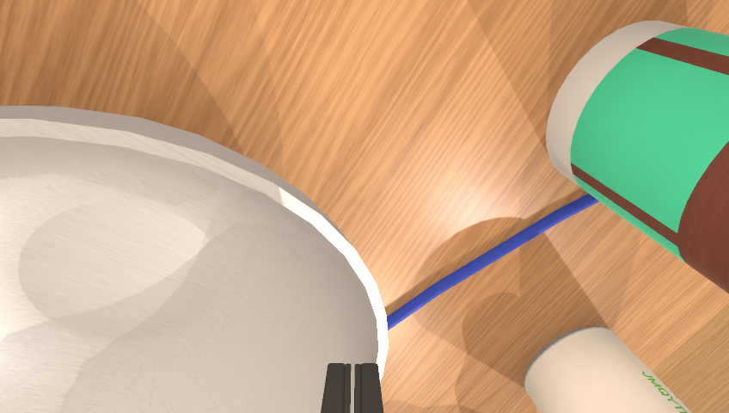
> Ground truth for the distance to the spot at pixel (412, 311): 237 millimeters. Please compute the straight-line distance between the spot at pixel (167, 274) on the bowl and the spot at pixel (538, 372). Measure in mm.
As the crow flies, the spot at pixel (167, 274) on the bowl to the spot at pixel (538, 372) is 255 millimetres.
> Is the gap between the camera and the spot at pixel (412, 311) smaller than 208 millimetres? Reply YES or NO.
NO
